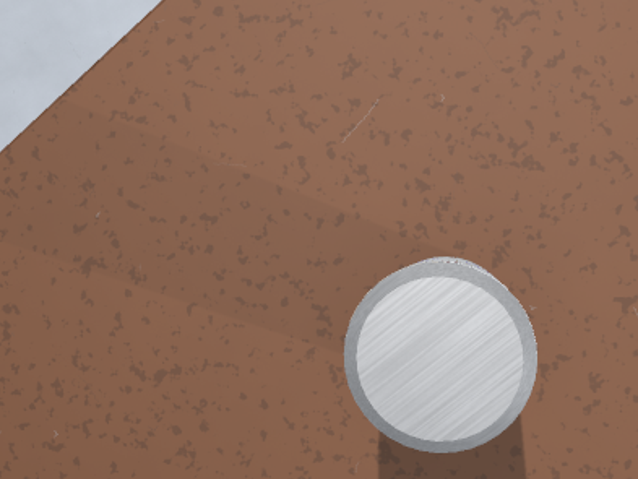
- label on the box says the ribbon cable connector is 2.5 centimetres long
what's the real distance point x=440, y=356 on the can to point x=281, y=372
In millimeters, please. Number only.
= 153
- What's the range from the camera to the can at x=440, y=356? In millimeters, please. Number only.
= 260
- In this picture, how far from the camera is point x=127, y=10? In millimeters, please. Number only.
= 1056
